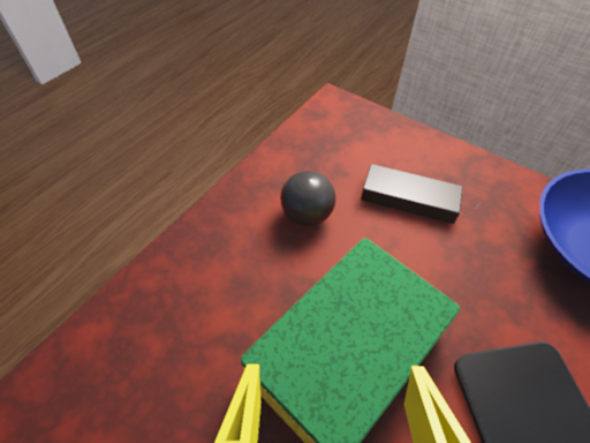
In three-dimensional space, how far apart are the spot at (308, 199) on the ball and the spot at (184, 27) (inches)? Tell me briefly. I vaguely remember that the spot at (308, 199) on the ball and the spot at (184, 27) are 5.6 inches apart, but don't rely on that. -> approx 77.6 inches
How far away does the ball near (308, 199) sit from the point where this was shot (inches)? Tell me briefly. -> Around 11.3 inches.
